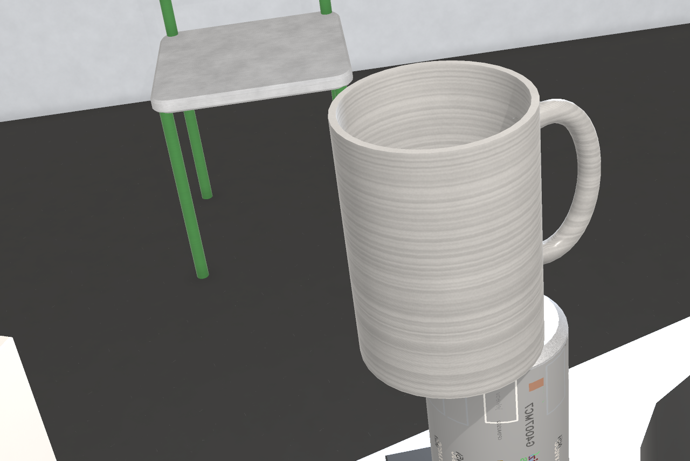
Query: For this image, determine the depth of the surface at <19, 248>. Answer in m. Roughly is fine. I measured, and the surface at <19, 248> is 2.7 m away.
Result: 2.7
